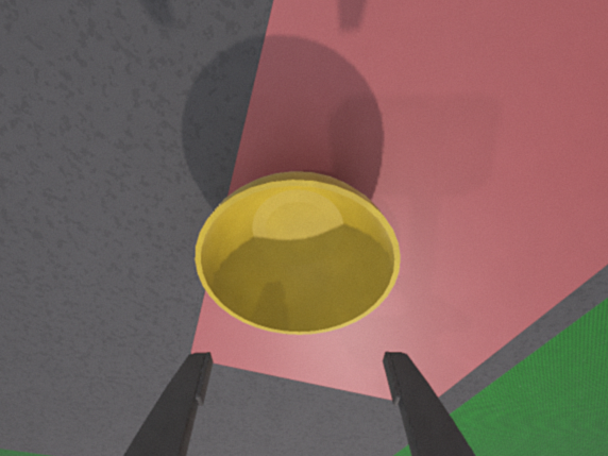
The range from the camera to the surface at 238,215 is 19 cm.
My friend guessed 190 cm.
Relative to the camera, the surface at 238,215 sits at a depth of 19 cm.
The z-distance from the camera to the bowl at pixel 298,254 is 22 cm.
